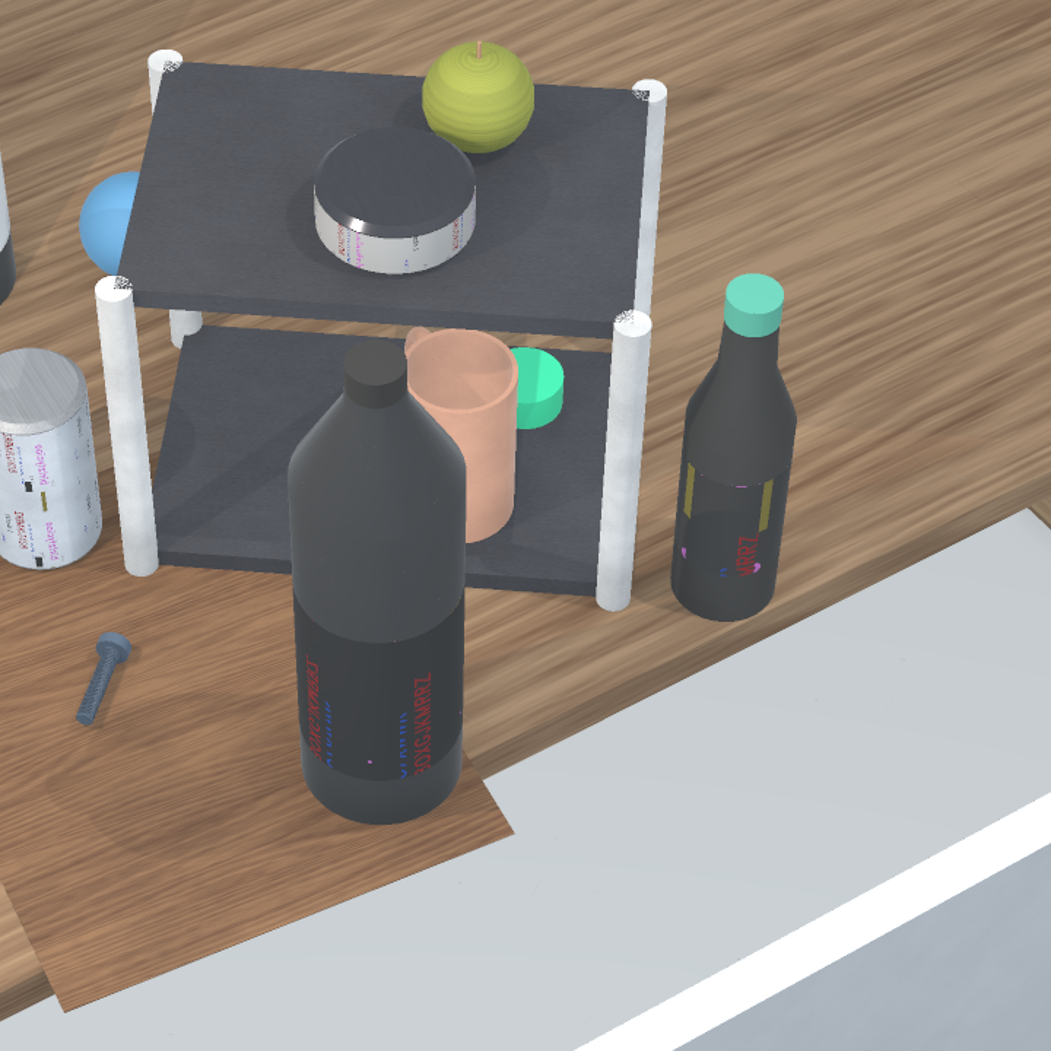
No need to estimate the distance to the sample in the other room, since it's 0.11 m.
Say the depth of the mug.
About 1.73 m.

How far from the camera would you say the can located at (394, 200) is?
About 1.63 m.

